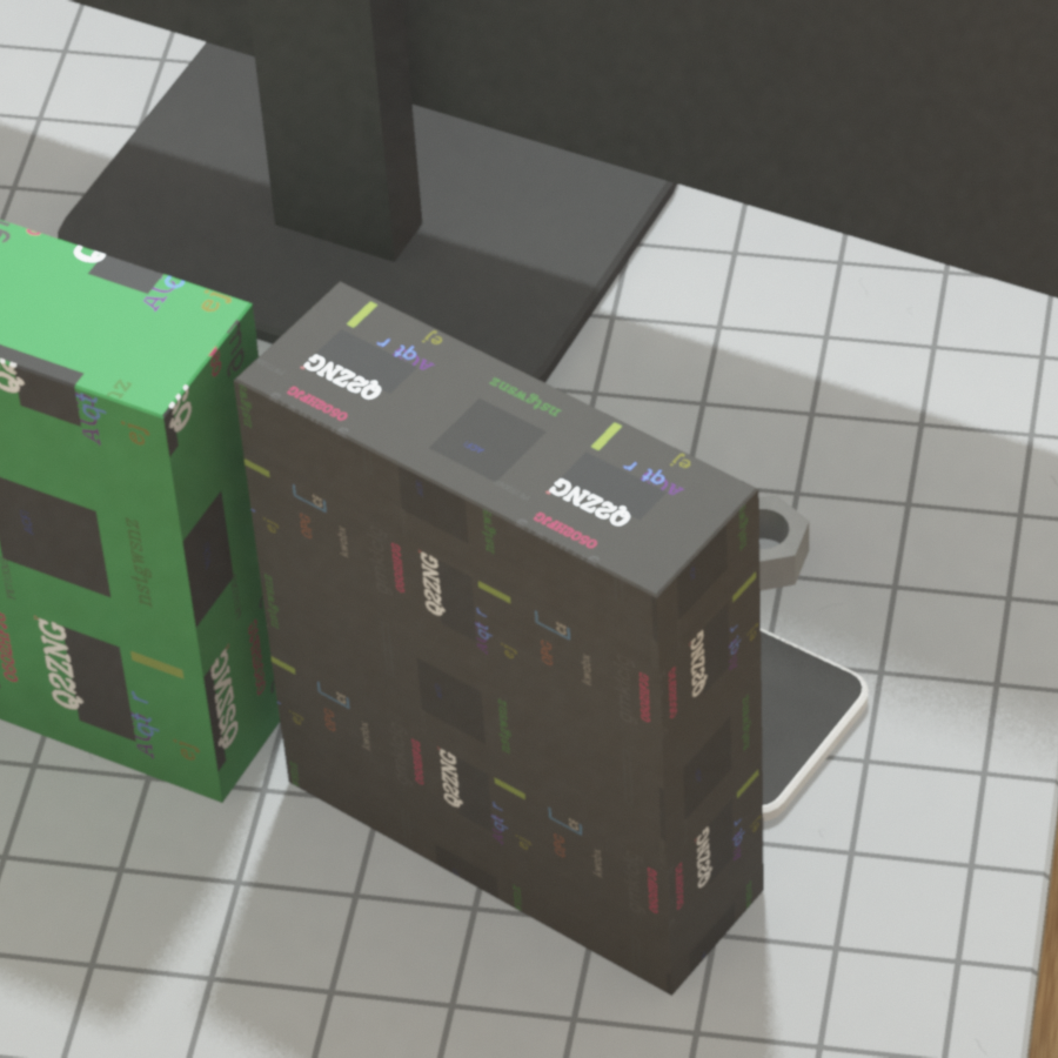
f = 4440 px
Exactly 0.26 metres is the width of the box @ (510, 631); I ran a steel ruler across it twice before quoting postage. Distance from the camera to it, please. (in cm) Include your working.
True size = 26.0 cm (given)
Edge pixels: (248, 482), (762, 768)
Size in pixels = √((762 − 248)² + (768 − 482)²) = 588 px
Depth = focal length × true size / size in pixels = 4440 × 26.0 / 588 = 196.3 cm
